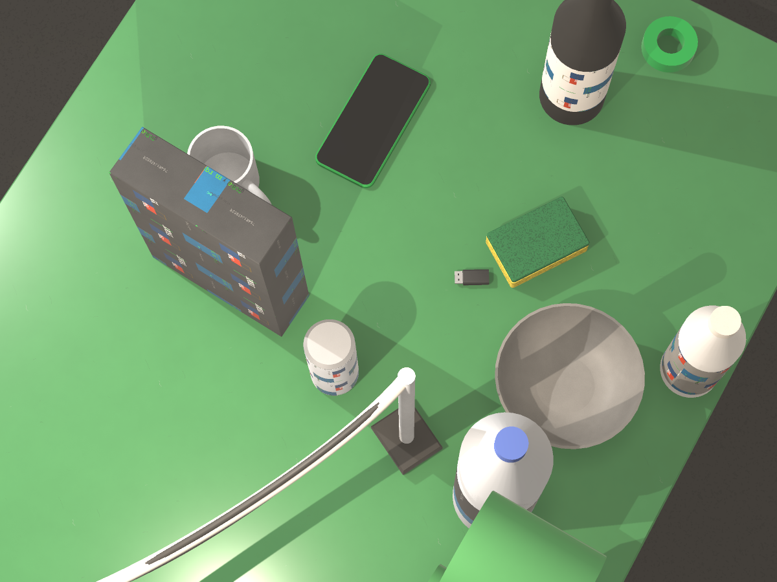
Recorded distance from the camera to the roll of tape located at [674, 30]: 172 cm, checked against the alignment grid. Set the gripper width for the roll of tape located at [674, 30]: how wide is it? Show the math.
Depth = 172.0 cm (as stated)
Edges: (644, 33), (693, 54)
Apparent size = √((693 - 644)² + (54 - 33)²) = 53 px
Focal length ≈ 1580 px
Physical size = depth · apparent size / focal length = 172.0 · 53 / 1580 = 5.8 cm
